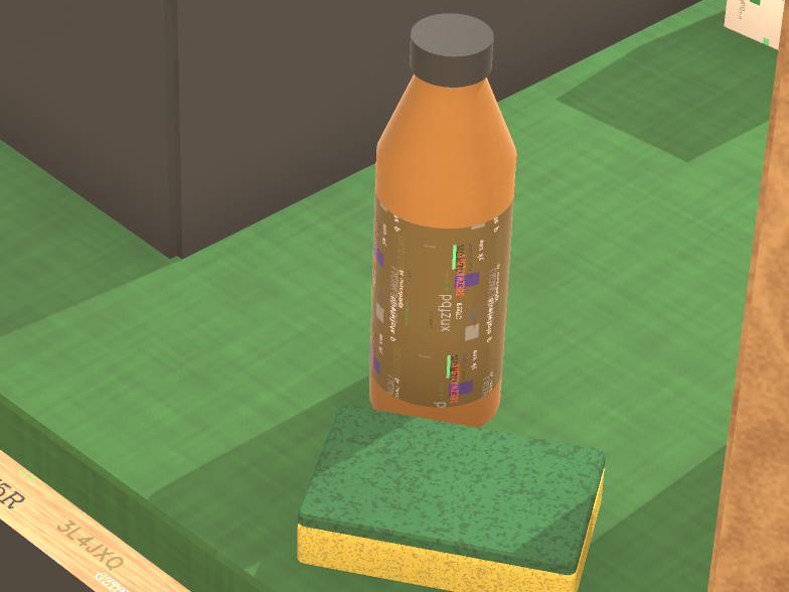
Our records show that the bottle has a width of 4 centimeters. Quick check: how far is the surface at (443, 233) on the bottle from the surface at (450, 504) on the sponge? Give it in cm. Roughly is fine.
8
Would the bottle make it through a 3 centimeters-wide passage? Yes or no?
No.
